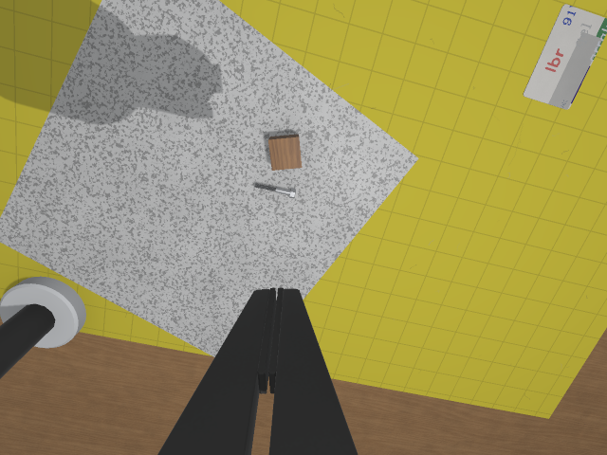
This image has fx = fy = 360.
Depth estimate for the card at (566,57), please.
35.8 centimetres.
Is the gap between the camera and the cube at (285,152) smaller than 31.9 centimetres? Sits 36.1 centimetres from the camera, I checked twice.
No.
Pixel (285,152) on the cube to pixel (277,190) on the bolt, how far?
5.2 centimetres.
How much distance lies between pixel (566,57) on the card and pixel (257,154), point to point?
33.3 centimetres.
